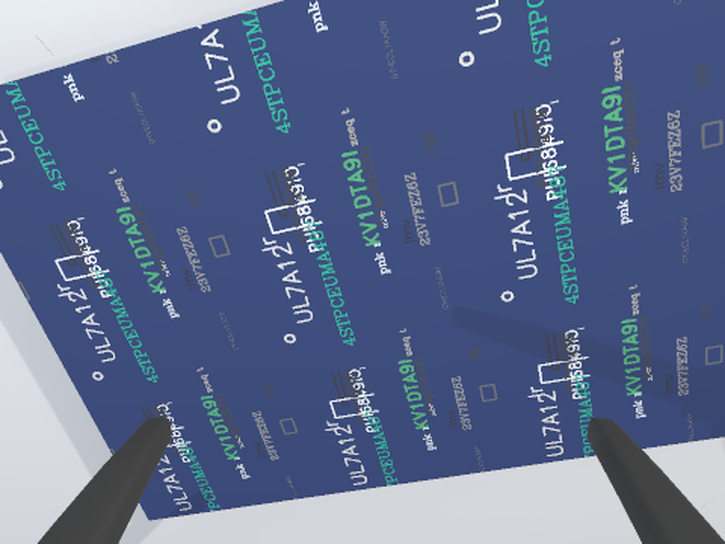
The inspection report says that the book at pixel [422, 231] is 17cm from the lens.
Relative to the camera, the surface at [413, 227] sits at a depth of 17cm.
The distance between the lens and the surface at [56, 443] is 24cm.
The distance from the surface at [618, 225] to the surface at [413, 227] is 6cm.
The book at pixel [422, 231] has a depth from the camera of 17cm.
